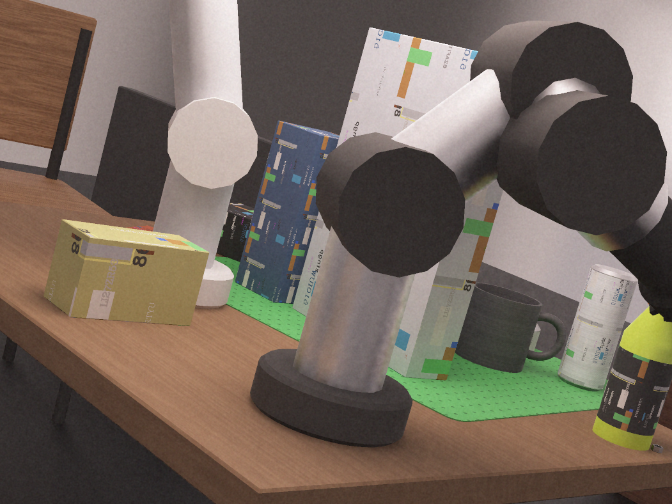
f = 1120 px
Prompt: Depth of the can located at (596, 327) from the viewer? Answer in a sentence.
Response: The can located at (596, 327) is at a depth of 1216 mm.

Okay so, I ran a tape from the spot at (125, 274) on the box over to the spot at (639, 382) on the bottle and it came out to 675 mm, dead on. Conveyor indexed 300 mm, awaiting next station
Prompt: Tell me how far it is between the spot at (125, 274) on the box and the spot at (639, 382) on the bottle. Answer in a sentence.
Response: Between the spot at (125, 274) on the box and the spot at (639, 382) on the bottle, the distance is 675 mm.

